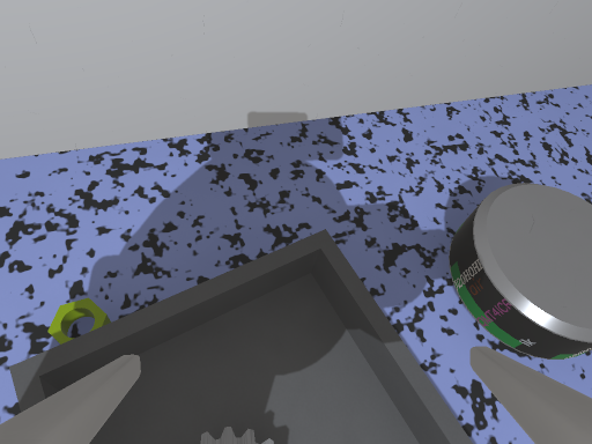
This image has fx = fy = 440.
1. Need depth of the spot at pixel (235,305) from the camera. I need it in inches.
around 7.7 inches
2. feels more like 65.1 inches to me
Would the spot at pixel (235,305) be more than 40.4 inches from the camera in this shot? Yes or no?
no
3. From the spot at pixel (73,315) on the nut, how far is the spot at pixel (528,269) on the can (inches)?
around 7.8 inches
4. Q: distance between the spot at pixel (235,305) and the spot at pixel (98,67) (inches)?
around 19 inches
